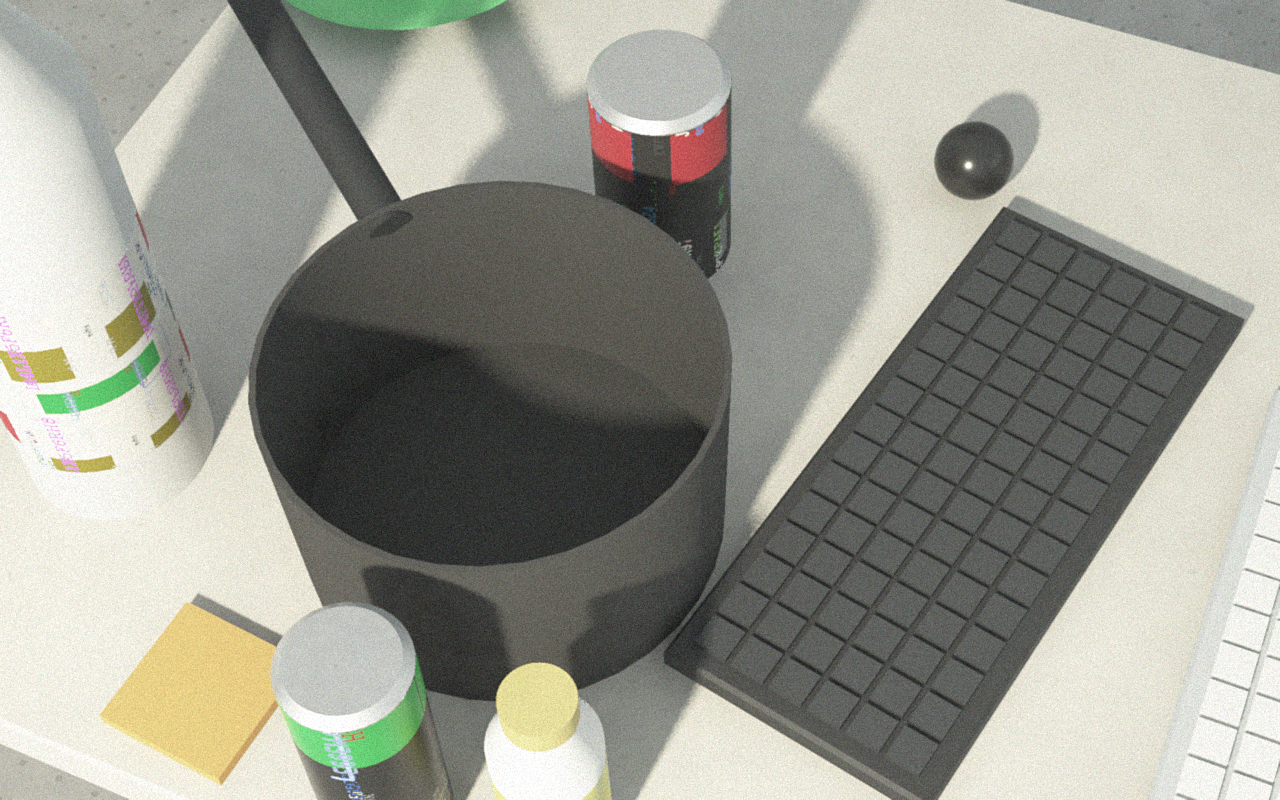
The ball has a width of 3.9 centimeters.
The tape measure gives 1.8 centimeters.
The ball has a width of 1.8 centimeters.
